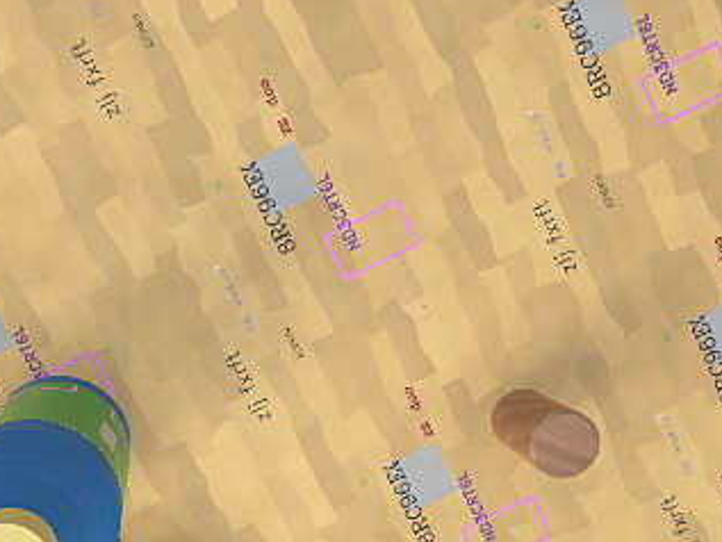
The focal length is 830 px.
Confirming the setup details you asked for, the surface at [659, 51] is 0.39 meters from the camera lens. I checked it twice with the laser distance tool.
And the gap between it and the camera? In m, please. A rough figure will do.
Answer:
0.39 meters
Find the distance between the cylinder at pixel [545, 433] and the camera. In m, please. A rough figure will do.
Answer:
Approx. 0.35 meters
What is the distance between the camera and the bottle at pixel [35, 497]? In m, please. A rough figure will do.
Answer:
Approx. 0.24 meters
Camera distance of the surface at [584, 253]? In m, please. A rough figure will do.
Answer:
Approx. 0.39 meters
